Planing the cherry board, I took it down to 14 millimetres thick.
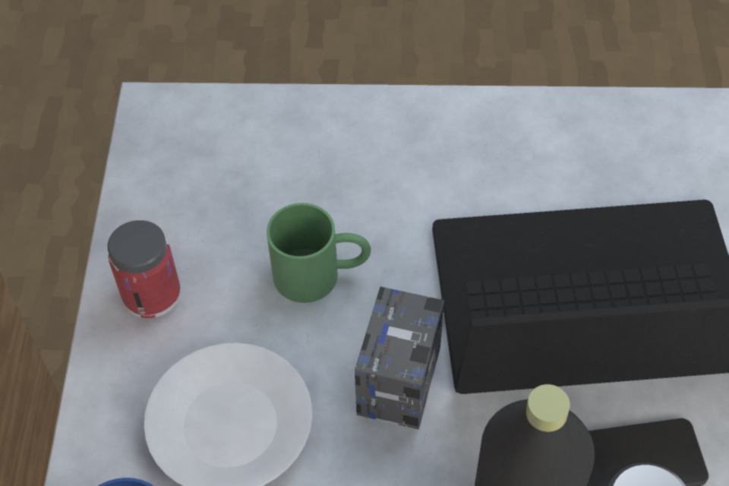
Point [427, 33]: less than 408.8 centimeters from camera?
yes
